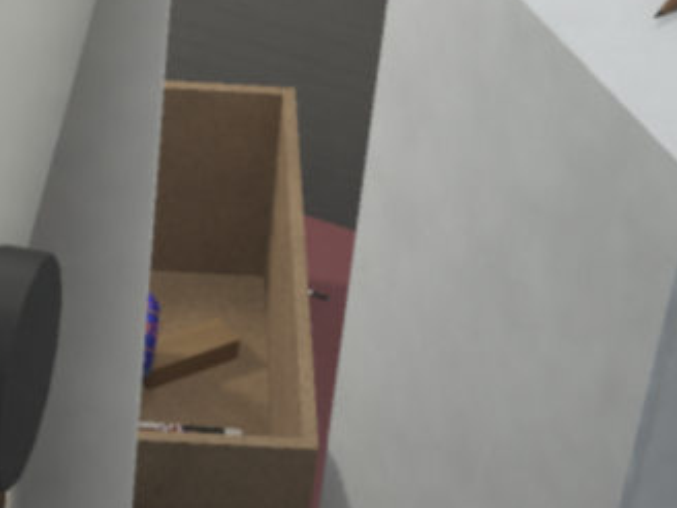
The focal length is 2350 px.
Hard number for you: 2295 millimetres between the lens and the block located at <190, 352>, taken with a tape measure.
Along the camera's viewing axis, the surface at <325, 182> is 2819 millimetres out.
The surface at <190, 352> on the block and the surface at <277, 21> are 566 millimetres apart.
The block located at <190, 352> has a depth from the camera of 2295 millimetres.
